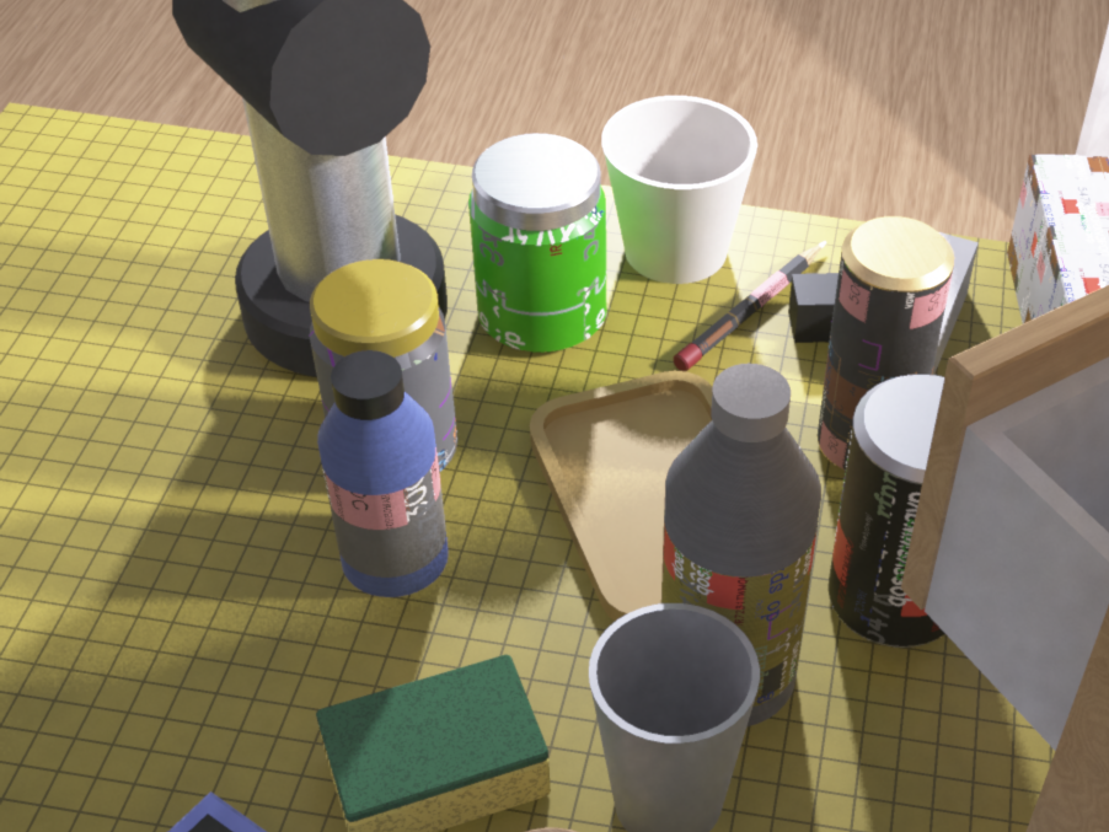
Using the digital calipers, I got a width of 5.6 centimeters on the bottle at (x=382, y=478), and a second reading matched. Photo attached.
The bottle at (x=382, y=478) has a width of 5.6 centimeters.
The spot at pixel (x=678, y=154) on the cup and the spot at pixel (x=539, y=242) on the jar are 17.5 centimeters apart.
